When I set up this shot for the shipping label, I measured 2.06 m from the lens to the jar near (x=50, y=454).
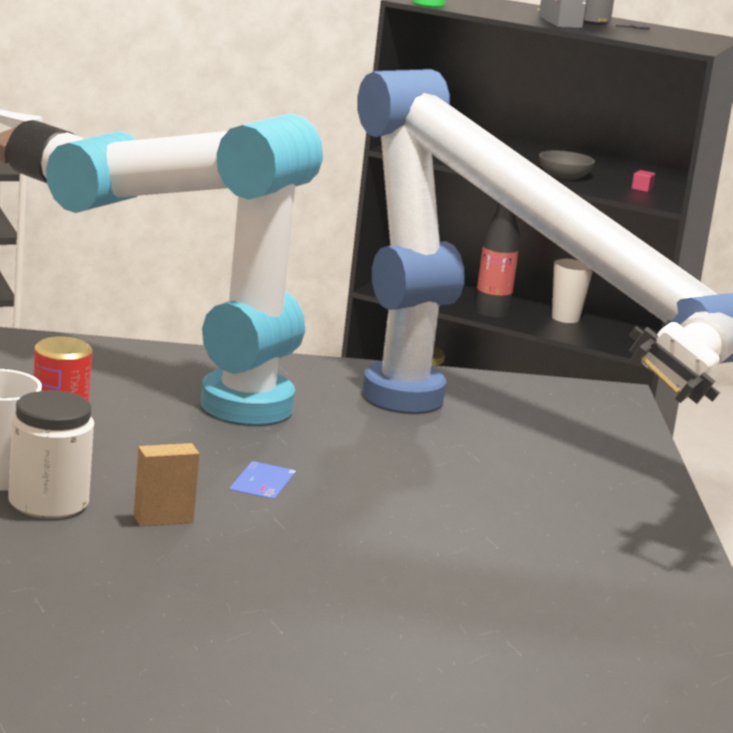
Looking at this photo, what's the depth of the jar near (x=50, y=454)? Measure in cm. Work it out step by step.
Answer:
Distance from the camera = 206.0 cm, as given
So the depth is 206.0 cm.
